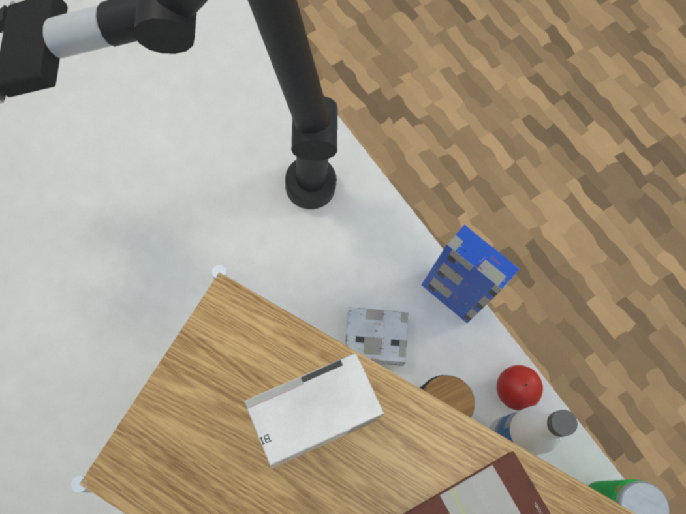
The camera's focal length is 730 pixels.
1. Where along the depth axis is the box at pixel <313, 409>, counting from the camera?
roughly 25.3 inches
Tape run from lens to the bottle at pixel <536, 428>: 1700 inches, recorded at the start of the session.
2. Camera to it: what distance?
I think there's been a mix-up: it looks like 35.6 inches, not 1700 inches.
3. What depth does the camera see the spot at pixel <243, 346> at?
roughly 28.9 inches
